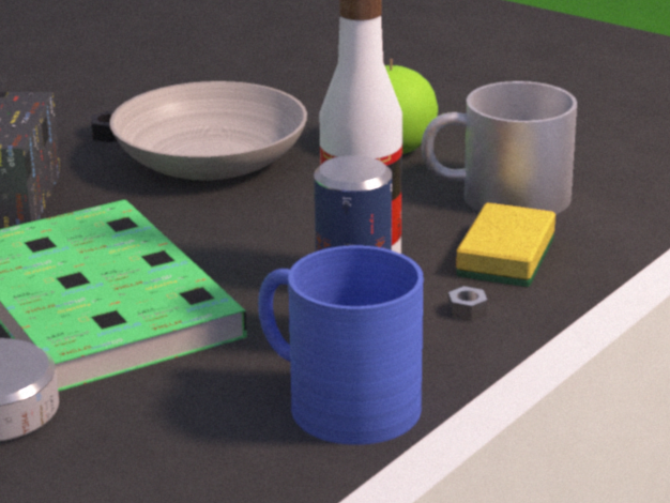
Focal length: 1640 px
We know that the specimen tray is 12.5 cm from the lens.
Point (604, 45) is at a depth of 171.4 cm.
